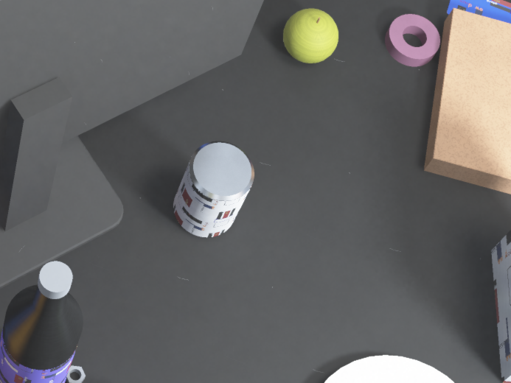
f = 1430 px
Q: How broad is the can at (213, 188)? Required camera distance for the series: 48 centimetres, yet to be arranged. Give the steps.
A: Depth ≈ 158.4 cm
Opposite edges: (183, 176), (243, 201)
Apparent span = √((243 − 183)² + (201 − 176)²) = 65 px
Actual span = depth × apparent span / focal length = 158.4 × 65 / 1430 = 7.2 cm
